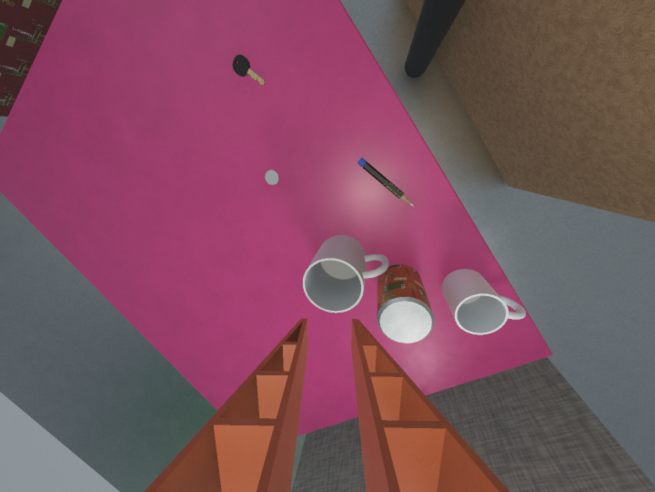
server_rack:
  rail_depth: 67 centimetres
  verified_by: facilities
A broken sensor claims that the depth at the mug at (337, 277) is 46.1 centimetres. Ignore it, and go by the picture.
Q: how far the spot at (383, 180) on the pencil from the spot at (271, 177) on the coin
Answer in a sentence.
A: A straight line from the spot at (383, 180) on the pencil to the spot at (271, 177) on the coin would be 18 centimetres long.
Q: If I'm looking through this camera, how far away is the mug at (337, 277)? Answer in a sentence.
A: The depth of the mug at (337, 277) is 44 centimetres.
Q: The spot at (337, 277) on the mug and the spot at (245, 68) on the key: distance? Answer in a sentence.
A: As the crow flies, the spot at (337, 277) on the mug to the spot at (245, 68) on the key is 35.1 centimetres.
